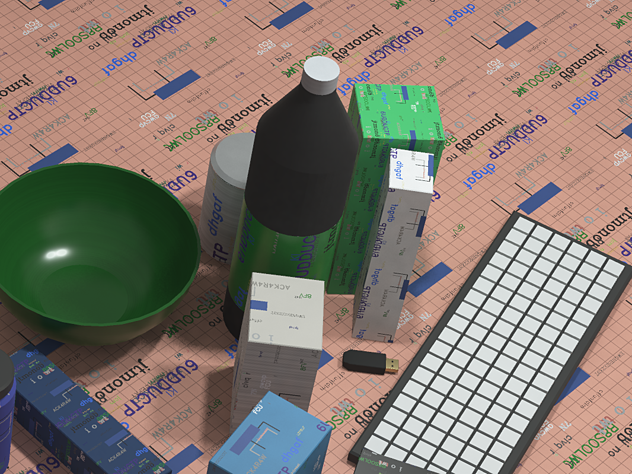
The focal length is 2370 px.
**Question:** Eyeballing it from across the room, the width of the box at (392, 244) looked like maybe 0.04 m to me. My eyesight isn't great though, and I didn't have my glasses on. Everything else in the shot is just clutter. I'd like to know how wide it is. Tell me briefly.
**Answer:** roughly 0.05 m

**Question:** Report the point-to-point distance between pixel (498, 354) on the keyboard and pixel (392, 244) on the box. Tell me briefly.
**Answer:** roughly 0.17 m

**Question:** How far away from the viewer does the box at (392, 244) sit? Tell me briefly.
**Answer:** The depth is 2.08 m.

